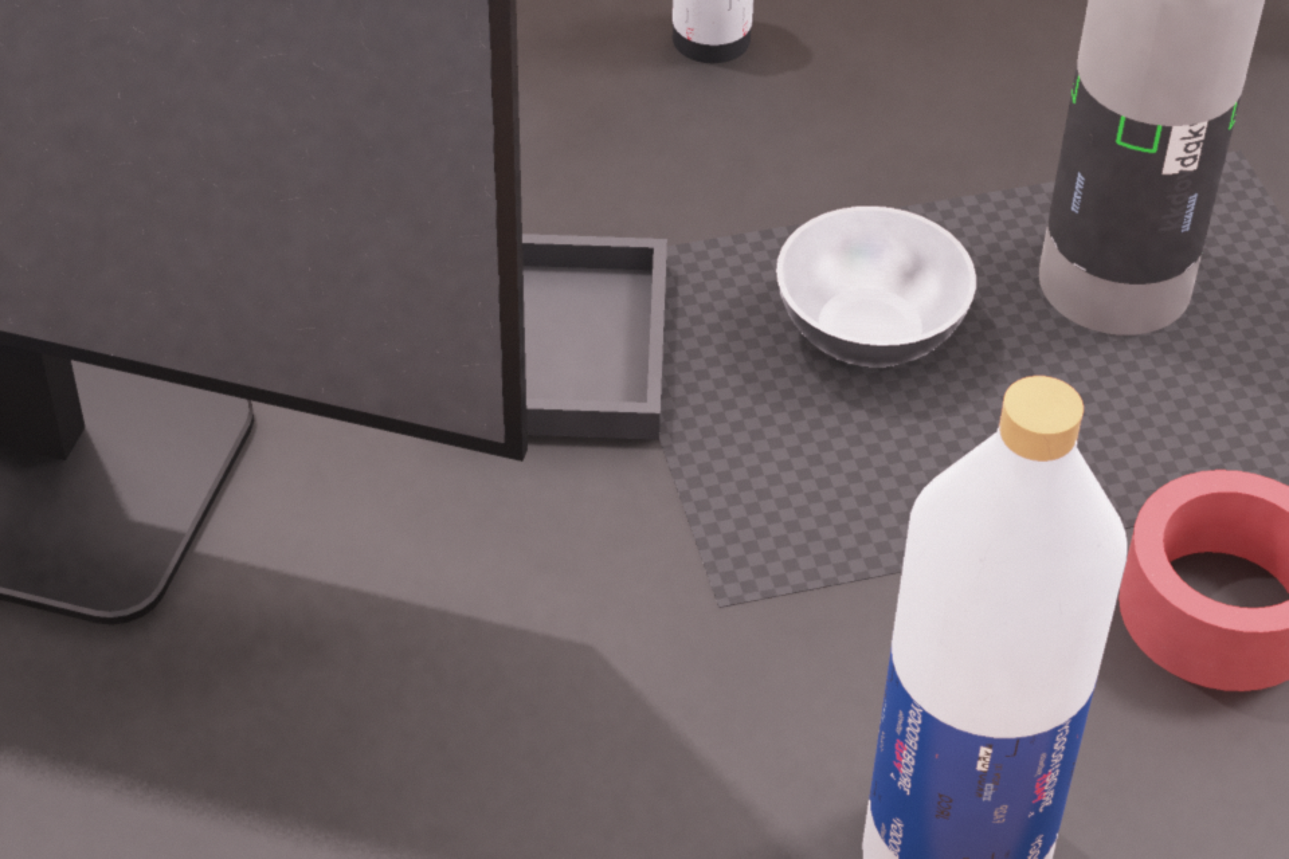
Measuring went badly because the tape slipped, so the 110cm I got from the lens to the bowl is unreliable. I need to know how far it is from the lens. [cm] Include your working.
True span ≈ 10.8 cm
Opposite edges: (779, 287), (974, 287)
Span in pixels = 974 − 779 = 195 px
Focal length ≈ 2520 px
Distance = focal length × true span ÷ span in pixels = 2520 × 10.8 ÷ 195 = 139.6 cm
